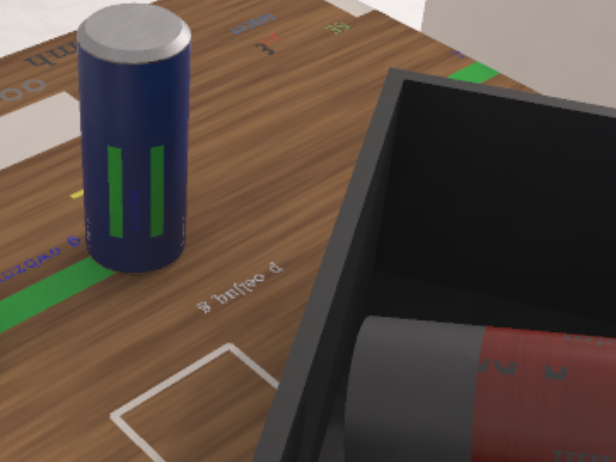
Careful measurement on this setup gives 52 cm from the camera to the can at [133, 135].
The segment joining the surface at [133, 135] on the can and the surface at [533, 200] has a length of 19.3 cm.
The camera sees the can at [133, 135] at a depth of 52 cm.
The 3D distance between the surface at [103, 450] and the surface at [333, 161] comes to 25.4 cm.
